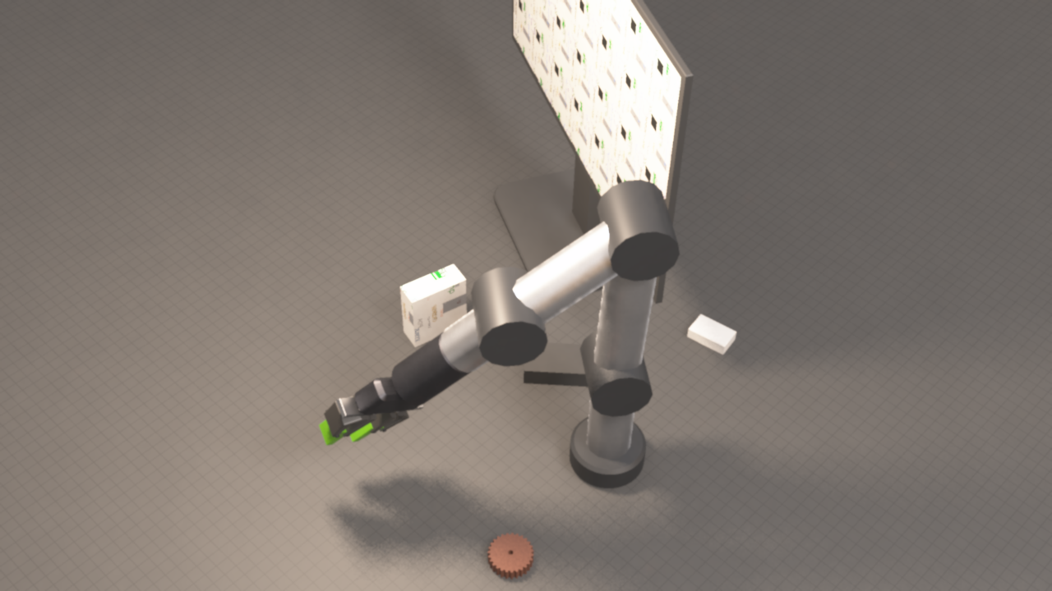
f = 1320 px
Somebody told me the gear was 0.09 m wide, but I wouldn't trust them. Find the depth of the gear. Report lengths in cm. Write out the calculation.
Actual size ≈ 4.7 cm
Opposite edges: (488, 556), (532, 556)
Size in the image = 532 - 488 = 44 px
Distance from the camera = focal length · actual size / size in the image = 1320 · 4.7 / 44 = 141.0 cm
